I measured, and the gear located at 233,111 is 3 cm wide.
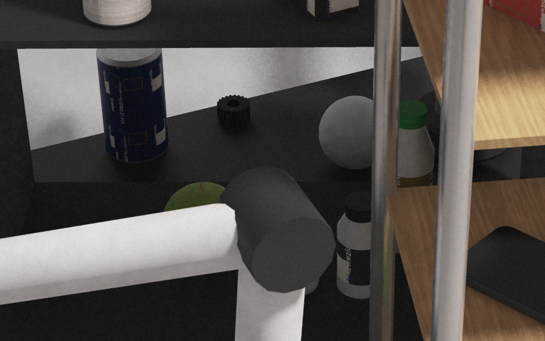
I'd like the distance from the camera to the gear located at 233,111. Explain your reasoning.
Real size ≈ 3.0 cm (as stated)
Edges: (217, 112), (249, 110)
Size in the image = √((249 − 217)² + (112 − 110)²) = 32 px
Focal length ≈ 1520 px
Depth = focal length × real size ÷ size in the image = 1520 × 3.0 ÷ 32 = 142.5 cm
